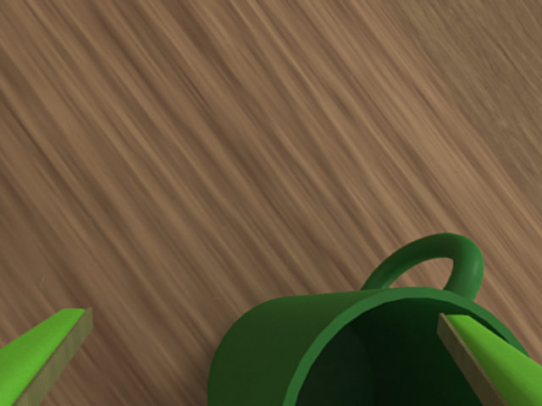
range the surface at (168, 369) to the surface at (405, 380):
0.1m
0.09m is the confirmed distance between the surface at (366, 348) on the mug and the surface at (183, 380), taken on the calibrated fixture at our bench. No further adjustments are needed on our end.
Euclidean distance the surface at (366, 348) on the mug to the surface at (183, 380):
0.09m
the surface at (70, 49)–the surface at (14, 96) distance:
0.04m
